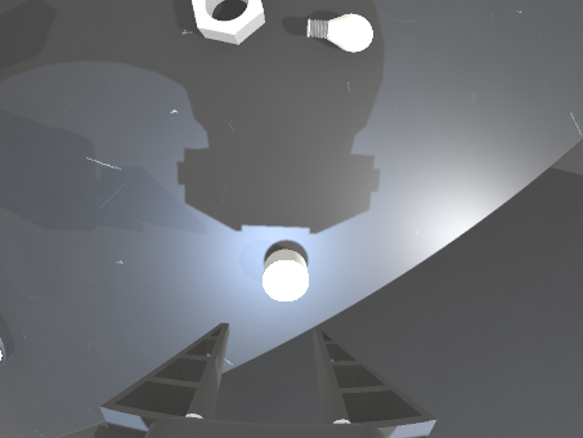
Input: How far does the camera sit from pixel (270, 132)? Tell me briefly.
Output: 187 millimeters, roughly.
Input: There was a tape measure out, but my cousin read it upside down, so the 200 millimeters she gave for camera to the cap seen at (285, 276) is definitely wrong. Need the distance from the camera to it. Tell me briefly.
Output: Somewhere near 191 millimeters.
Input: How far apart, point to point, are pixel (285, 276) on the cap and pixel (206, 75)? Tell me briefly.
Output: About 136 millimeters, straight-line.
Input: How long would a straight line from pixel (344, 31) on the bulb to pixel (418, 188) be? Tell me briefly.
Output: Approximately 112 millimeters.
